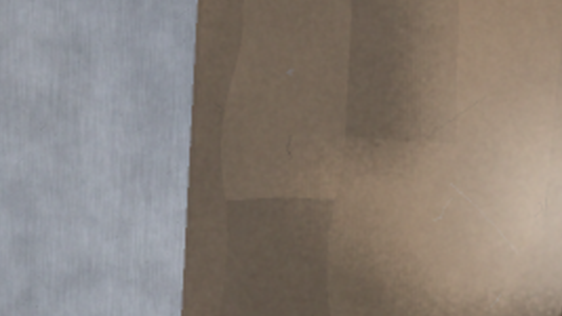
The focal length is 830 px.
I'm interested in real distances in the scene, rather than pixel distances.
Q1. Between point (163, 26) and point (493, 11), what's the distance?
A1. 0.805 m

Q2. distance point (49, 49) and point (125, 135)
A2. 0.127 m

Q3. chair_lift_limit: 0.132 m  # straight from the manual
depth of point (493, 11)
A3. 0.194 m

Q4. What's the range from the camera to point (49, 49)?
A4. 1.001 m

